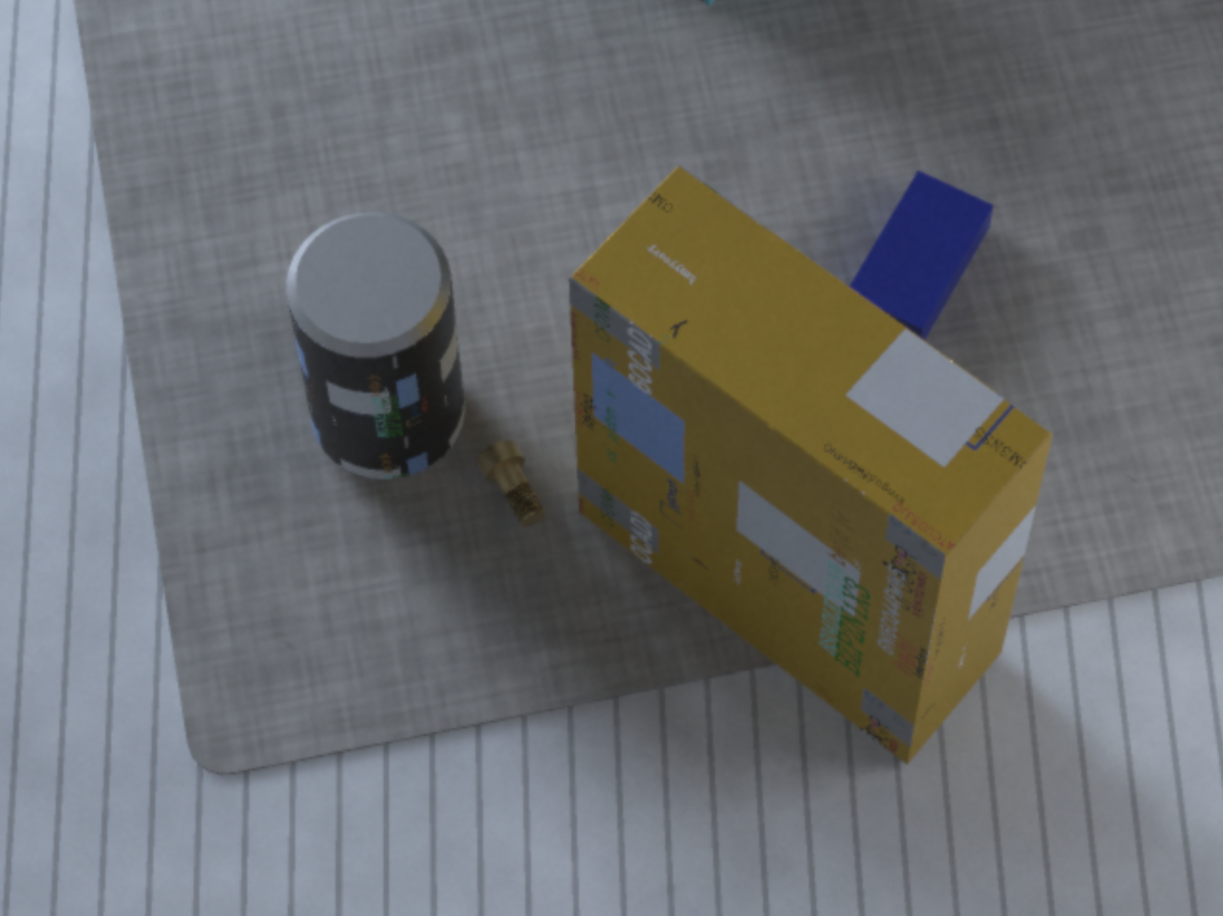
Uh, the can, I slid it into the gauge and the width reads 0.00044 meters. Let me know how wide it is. About 0.06 meters, going by the photo. Is 0.00044 meters a typo?
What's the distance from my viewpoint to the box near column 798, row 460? The box near column 798, row 460 sits about 1.23 meters away.
